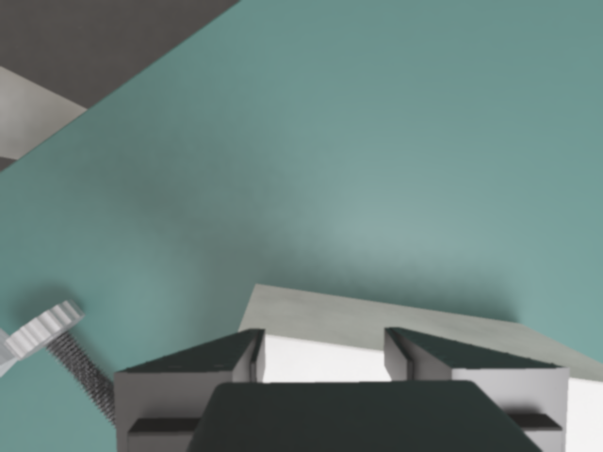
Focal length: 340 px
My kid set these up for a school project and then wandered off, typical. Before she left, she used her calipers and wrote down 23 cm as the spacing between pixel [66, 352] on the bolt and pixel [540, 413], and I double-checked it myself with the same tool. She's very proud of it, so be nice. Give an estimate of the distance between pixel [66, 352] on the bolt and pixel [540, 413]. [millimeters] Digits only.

230

